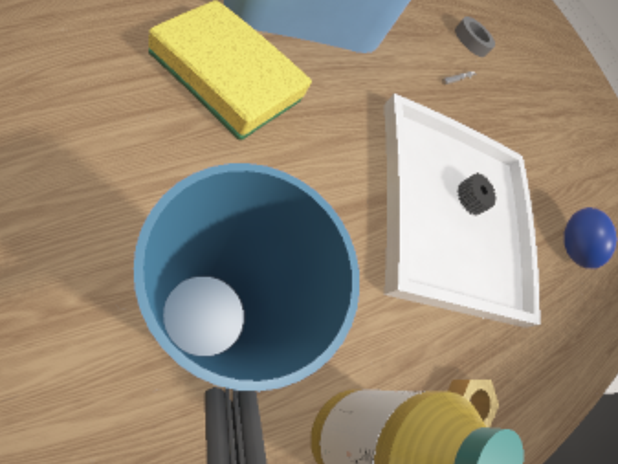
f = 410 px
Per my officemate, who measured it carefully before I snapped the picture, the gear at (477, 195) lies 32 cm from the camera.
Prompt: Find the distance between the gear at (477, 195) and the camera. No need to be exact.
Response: 32 cm.

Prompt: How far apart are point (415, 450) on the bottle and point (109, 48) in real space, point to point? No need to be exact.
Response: Approx. 32 cm.

